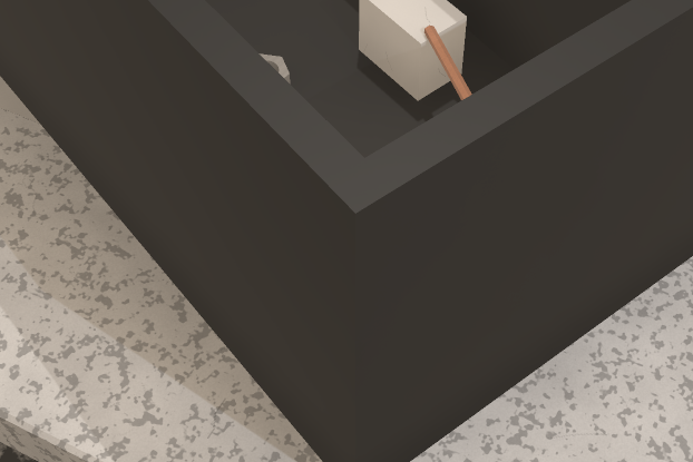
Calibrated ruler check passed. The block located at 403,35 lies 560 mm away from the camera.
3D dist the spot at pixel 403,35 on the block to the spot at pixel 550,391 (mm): 169
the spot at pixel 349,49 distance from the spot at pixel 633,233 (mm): 188
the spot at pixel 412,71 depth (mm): 571
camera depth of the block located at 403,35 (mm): 560
